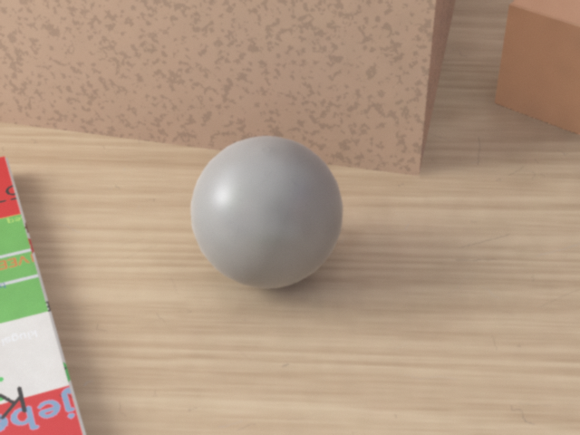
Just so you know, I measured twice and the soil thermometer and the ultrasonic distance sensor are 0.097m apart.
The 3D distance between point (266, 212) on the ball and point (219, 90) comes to 0.105m.
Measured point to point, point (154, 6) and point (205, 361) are 0.153m apart.
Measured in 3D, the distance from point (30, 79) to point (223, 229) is 0.154m.
